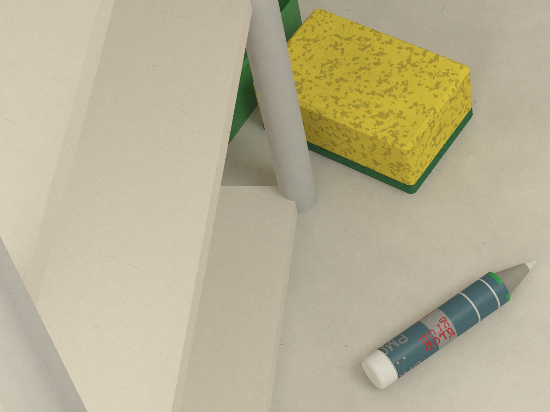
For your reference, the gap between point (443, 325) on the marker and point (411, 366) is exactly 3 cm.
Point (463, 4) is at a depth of 102.9 cm.
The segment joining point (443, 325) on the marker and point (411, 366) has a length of 3 cm.
